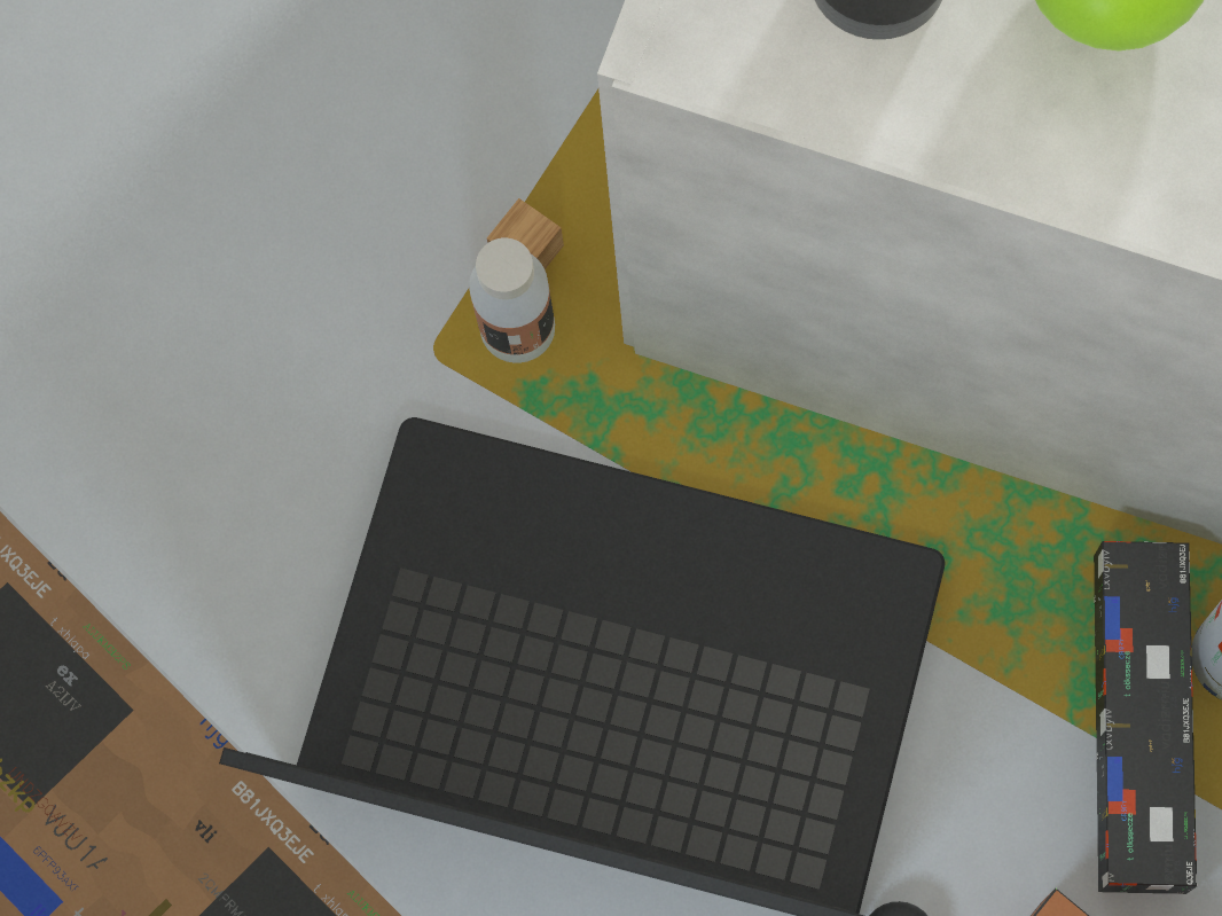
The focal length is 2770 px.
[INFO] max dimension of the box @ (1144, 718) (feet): 0.6
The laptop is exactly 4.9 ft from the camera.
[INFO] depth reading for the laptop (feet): 4.9
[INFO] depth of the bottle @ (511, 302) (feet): 4.8
